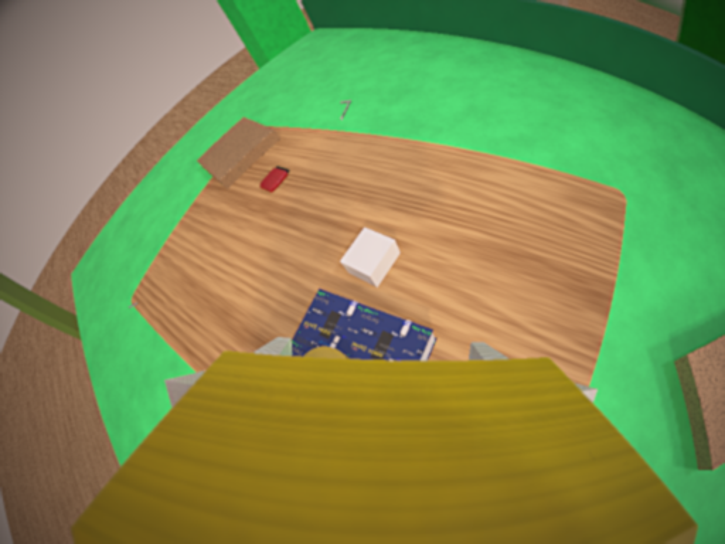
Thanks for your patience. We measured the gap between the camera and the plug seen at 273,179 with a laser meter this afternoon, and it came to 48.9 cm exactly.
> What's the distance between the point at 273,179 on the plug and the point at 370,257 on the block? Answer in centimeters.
About 23.6 cm.
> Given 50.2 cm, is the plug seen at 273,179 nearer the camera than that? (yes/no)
Yes.
